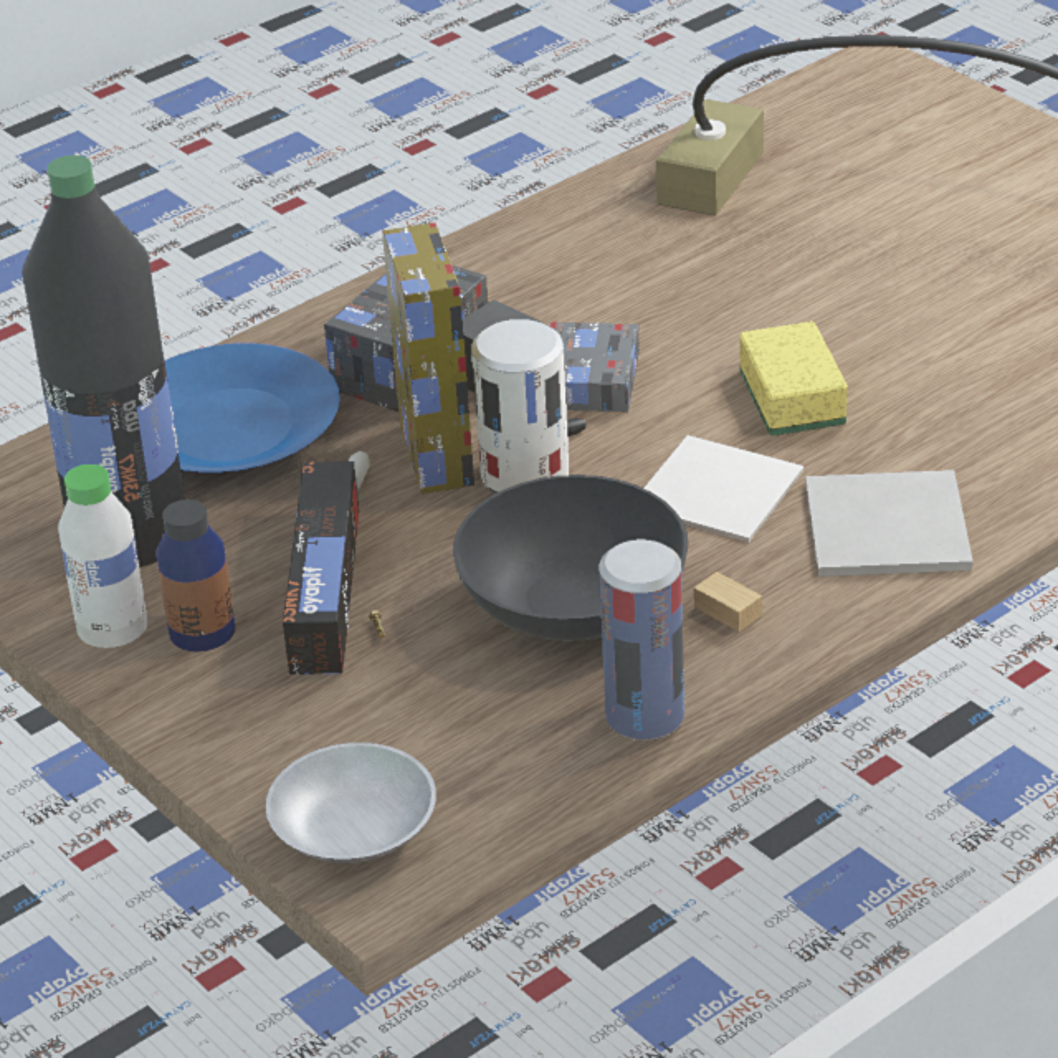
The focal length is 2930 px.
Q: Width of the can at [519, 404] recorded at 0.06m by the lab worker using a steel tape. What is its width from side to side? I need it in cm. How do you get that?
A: Actual size ~ 6.0 cm (as stated)
So the width is 6.0 cm.
